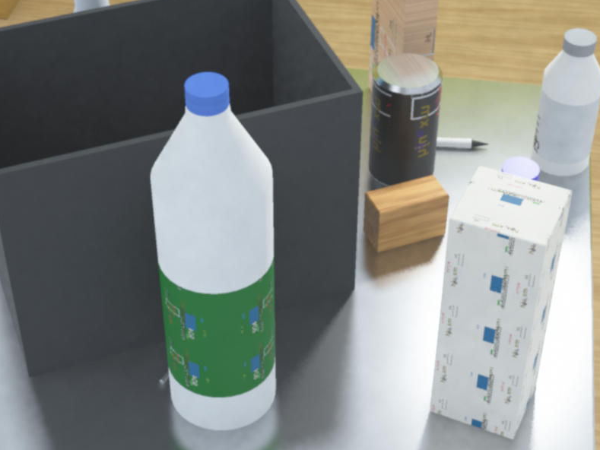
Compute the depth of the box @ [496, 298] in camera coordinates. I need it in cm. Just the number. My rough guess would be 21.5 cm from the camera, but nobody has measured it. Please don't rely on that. 95.4
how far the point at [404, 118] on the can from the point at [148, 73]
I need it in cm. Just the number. 24.4
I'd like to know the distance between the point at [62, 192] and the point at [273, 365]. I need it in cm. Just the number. 22.2
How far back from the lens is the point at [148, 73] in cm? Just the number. 117.8
